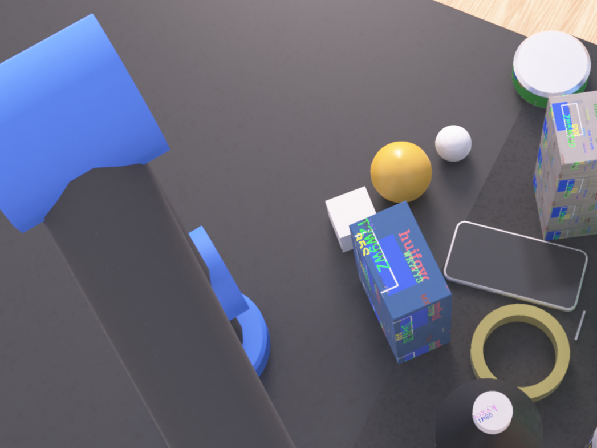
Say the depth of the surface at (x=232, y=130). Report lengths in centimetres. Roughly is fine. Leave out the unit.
135
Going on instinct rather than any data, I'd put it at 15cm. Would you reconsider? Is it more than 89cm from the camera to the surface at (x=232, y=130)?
yes
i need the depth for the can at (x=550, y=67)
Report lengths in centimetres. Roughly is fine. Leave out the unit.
129
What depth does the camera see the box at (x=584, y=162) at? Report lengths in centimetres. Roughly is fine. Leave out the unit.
107
